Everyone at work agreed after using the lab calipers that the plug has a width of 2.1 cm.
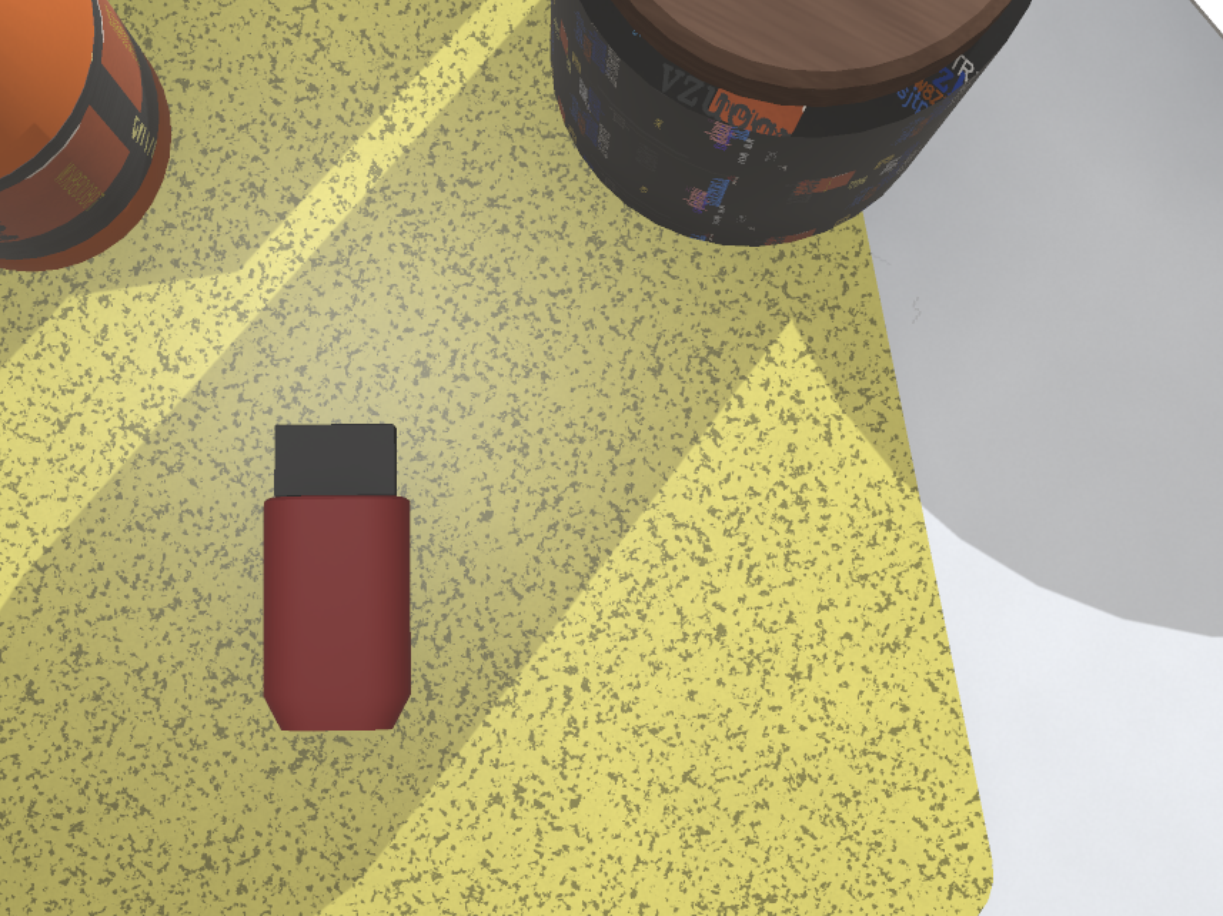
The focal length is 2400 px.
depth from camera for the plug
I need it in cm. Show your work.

Real span = 2.1 cm (from the question)
Edge pixels: (264, 577), (410, 577)
Span in the image = 410 - 264 = 146 px
Depth = focal length * real span / span in the image = 2400 * 2.1 / 146 = 34.5 cm
